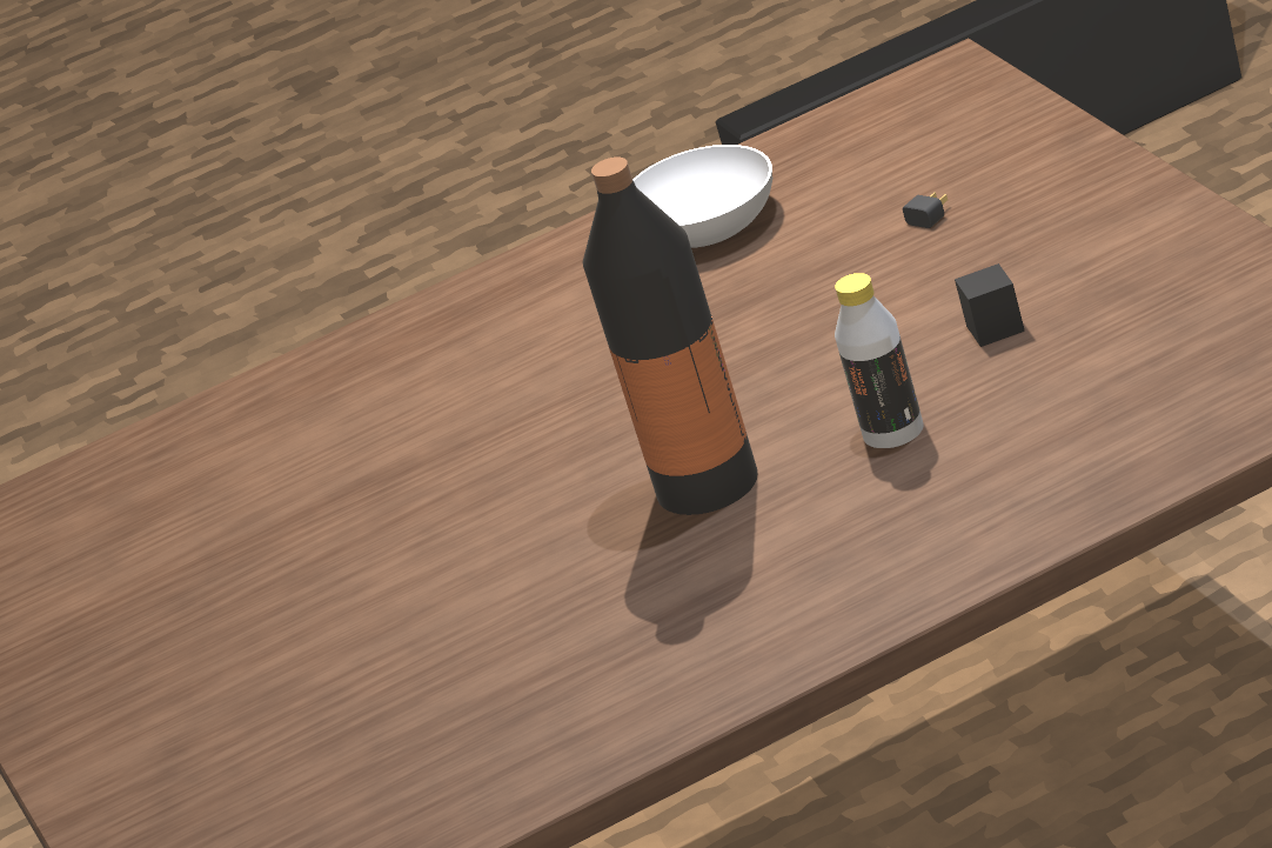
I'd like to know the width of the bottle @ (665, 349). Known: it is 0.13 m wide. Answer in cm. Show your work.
Physical size = 13.0 cm (your figure)
No estimate is needed, so the answer is 13.0 cm.
